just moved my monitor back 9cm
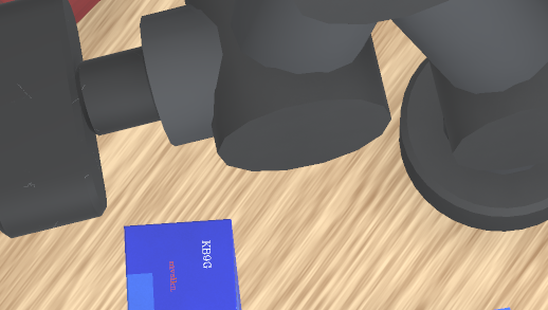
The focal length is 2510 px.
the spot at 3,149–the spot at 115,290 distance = 21cm
